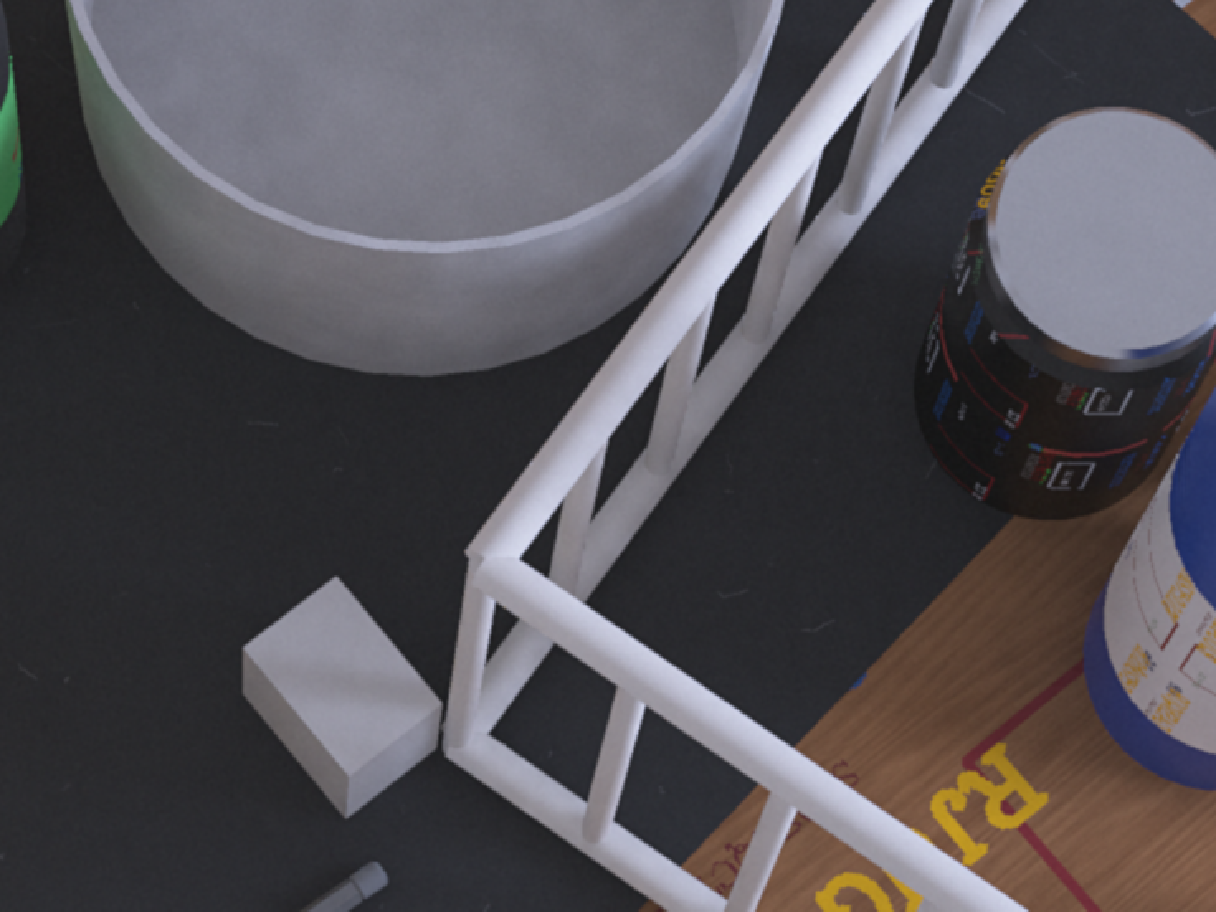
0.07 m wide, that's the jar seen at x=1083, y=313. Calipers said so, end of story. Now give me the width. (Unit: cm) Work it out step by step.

True span = 7.0 cm, as given
Answer: 7.0 cm
